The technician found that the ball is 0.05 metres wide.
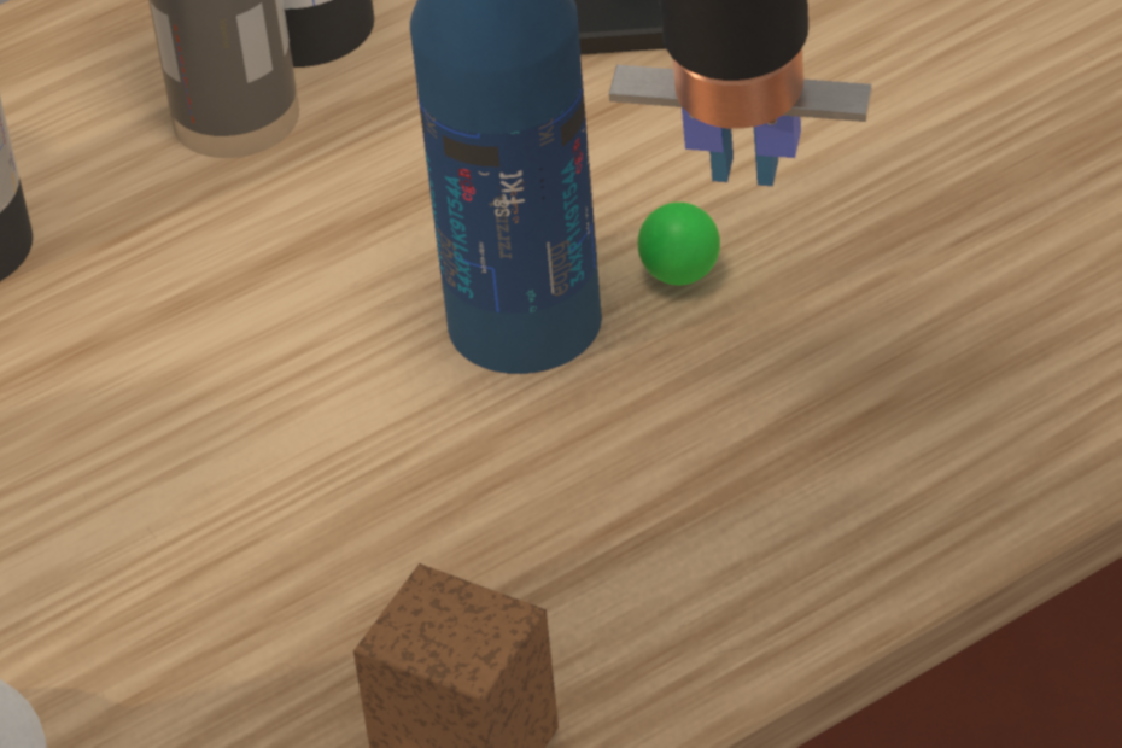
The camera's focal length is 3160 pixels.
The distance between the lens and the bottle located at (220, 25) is 2.01 metres.
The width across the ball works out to 0.05 metres.
